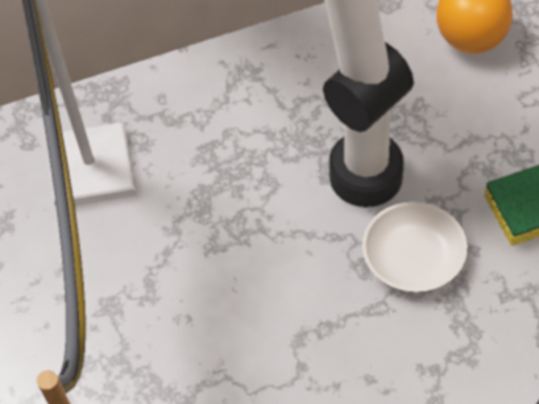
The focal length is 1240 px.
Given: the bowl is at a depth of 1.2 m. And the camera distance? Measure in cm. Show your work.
Depth = 120.0 cm (as stated)
Answer: 120.0 cm
